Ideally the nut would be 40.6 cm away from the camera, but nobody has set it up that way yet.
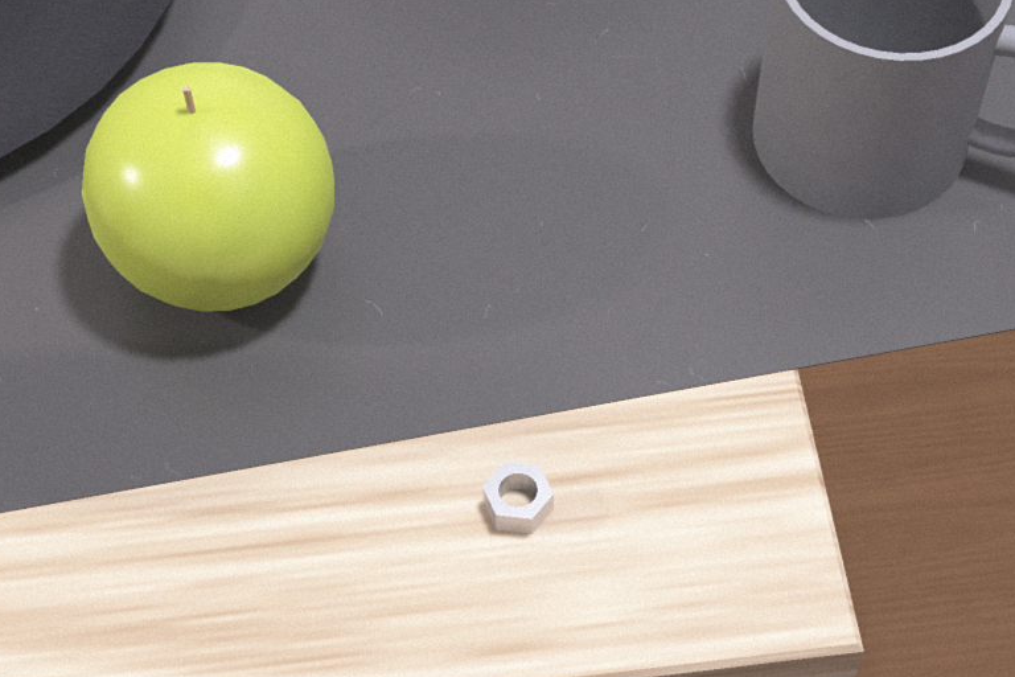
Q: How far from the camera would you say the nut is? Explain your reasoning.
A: Actual size ≈ 2.1 cm
Opposite edges: (484, 494), (553, 501)
Apparent size = sqrt((553 - 484)^2 + (501 - 494)^2) = 69 px
Focal length ≈ 1890 px
Distance from the camera = focal length * actual size / apparent size = 1890 * 2.1 / 69 = 57.5 cm
